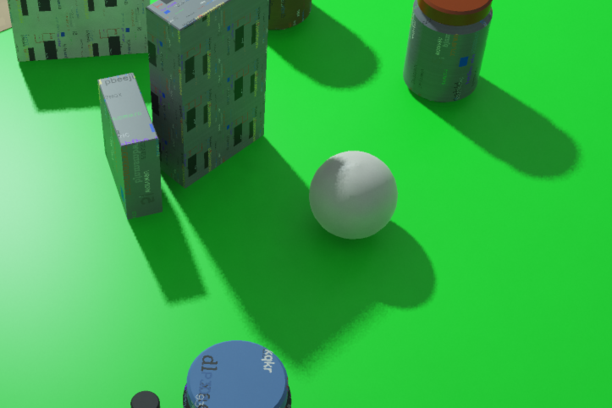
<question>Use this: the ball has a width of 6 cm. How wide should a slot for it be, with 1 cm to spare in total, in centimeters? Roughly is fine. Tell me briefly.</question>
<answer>That comes to 7 cm.</answer>
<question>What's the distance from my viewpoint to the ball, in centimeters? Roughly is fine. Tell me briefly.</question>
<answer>80 cm.</answer>
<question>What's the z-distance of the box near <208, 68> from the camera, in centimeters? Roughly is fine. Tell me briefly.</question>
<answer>81 cm.</answer>
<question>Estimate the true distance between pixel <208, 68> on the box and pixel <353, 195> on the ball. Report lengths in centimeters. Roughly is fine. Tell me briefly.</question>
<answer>Straight line: 13 cm.</answer>
